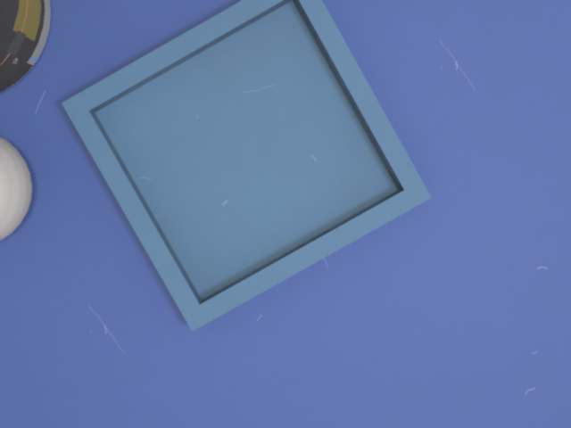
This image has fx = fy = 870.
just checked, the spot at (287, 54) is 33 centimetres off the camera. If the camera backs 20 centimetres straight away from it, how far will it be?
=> 53 centimetres
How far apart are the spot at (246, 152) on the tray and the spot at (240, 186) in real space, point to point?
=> 1.3 centimetres
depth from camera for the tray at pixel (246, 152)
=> 33.2 centimetres
